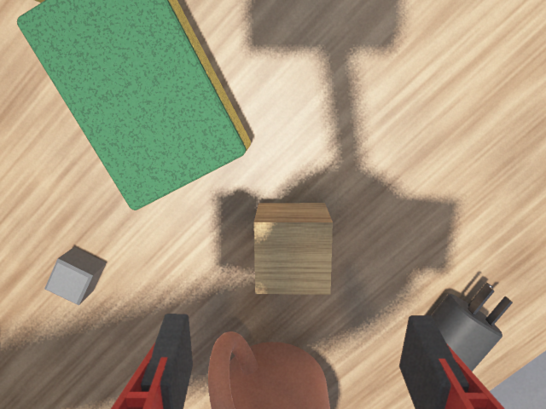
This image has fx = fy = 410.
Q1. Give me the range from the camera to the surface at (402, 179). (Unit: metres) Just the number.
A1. 0.233

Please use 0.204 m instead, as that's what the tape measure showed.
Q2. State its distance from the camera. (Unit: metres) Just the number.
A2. 0.204

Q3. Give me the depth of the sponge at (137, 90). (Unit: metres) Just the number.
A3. 0.165

